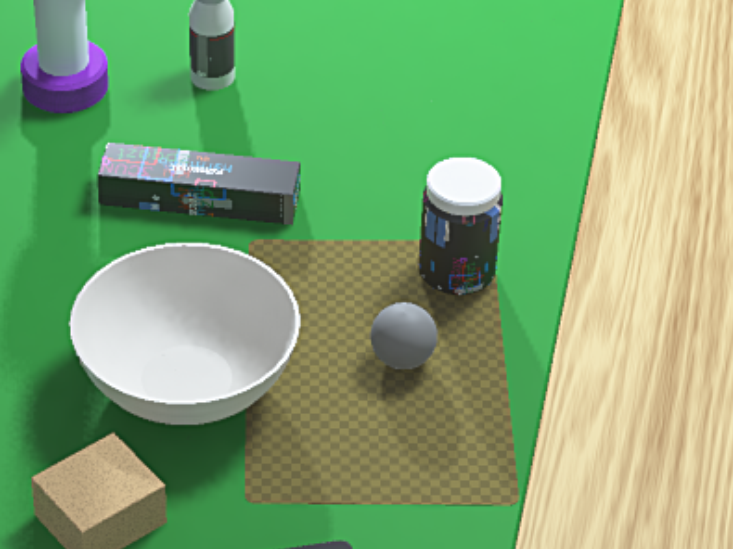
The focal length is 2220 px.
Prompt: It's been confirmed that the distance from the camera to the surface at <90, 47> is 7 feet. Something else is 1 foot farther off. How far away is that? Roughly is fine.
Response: 8 feet

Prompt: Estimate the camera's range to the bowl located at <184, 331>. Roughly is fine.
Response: 6 feet

